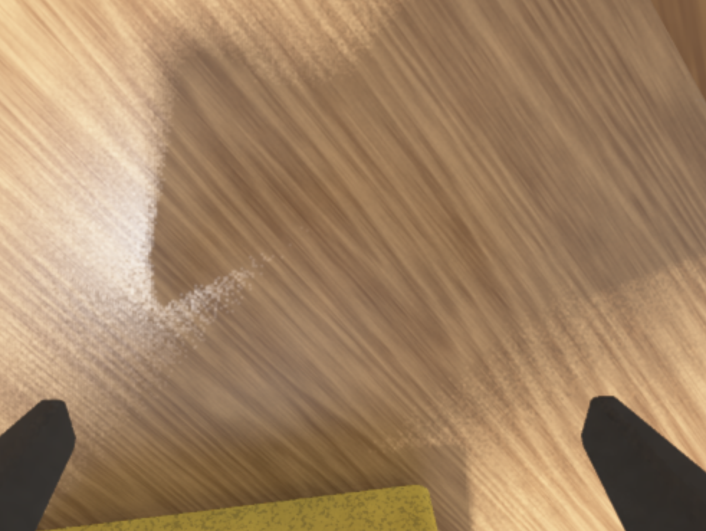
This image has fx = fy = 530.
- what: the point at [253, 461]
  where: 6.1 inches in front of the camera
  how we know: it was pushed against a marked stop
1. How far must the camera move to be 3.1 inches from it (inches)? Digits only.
3
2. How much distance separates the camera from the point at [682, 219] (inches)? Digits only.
5.1
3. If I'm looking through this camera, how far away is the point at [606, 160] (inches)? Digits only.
4.9
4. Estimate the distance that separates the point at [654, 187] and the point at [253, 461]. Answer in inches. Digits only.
5
